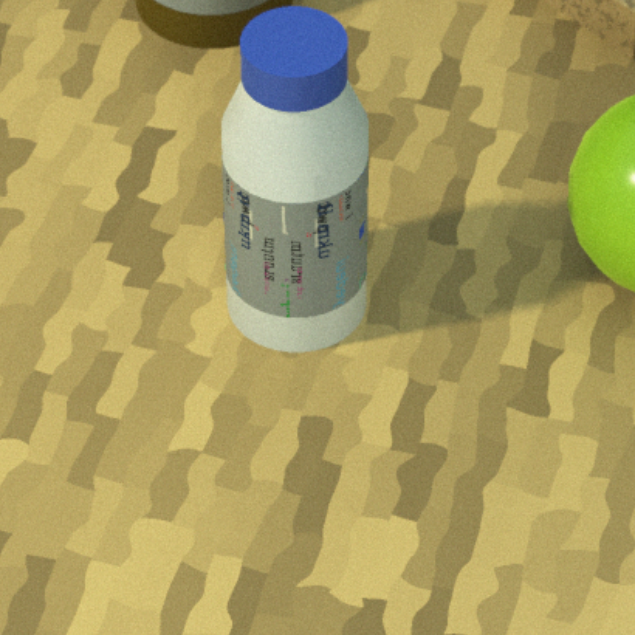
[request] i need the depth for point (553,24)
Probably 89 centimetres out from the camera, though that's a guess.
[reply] ~96 centimetres.
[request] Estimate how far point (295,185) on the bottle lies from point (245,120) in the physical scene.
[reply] ~2 centimetres.
